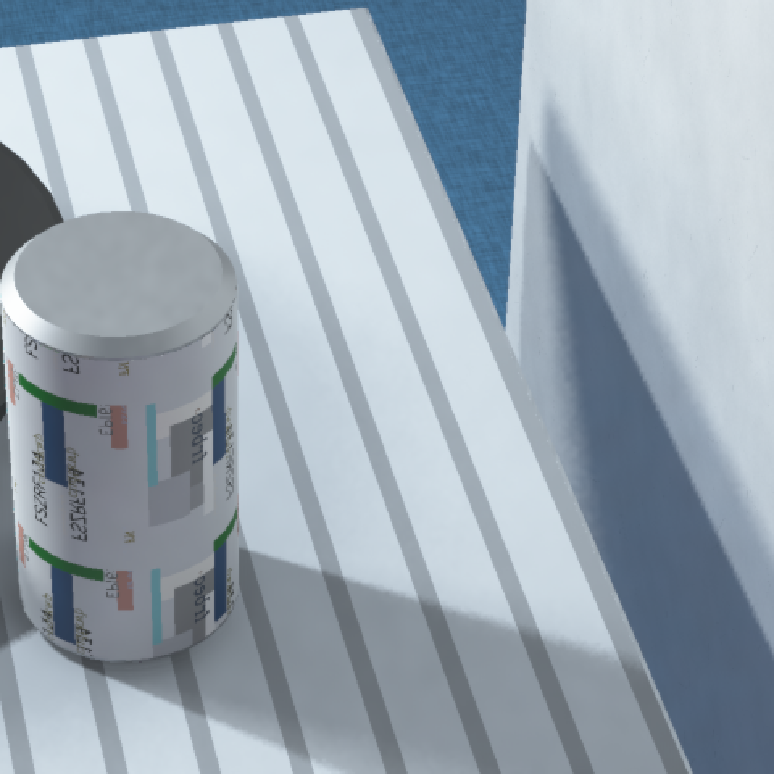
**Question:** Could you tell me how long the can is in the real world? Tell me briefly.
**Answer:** Roughly 13.3 cm.

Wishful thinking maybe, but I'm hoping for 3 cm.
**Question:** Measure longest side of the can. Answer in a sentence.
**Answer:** It comes to about 13.3 cm.

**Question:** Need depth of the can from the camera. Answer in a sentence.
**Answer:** It's roughly 85.8 cm from the lens.

